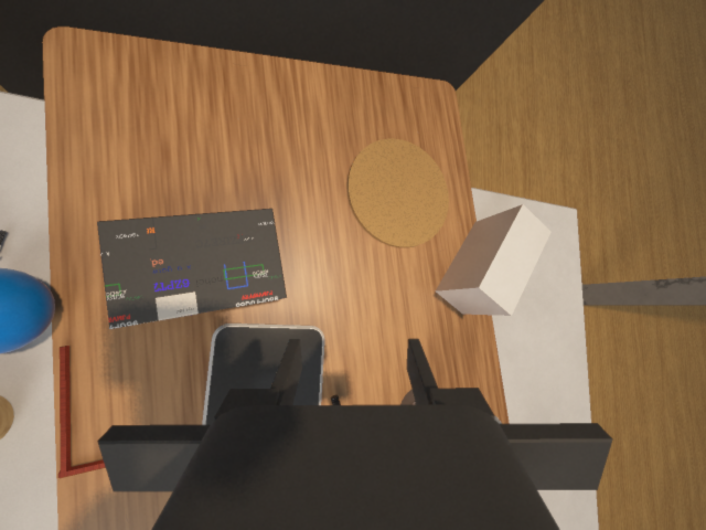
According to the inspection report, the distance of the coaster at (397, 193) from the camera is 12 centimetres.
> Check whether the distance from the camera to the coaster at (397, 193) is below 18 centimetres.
yes
